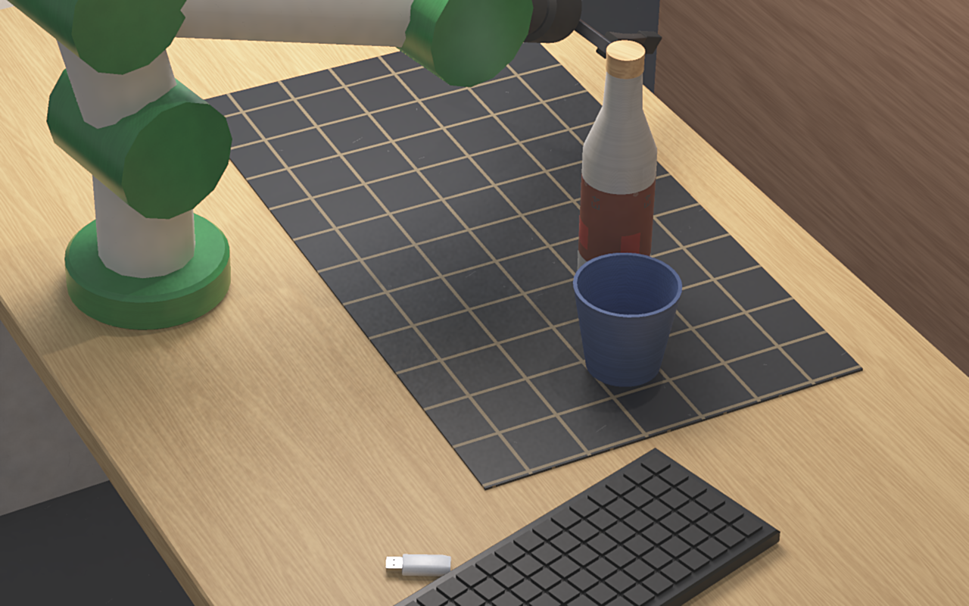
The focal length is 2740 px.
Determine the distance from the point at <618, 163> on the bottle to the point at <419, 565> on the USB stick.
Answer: 0.39 meters.
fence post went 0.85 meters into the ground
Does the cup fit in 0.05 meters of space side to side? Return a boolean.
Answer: False
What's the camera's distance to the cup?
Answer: 2.12 meters.
